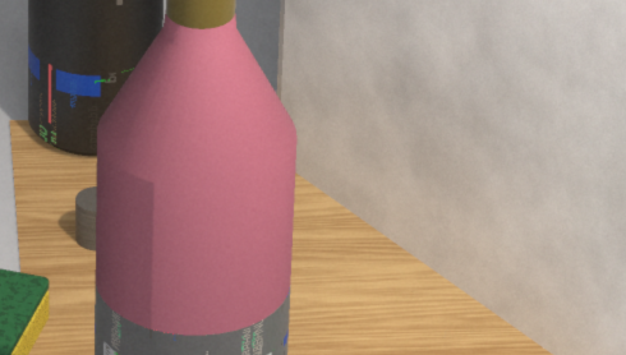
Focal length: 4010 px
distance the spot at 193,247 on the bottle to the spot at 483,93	0.3 m.
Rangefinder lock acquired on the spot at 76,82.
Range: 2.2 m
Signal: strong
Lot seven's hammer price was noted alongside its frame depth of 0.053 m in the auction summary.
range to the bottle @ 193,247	1.8 m.
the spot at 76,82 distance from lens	2.2 m.
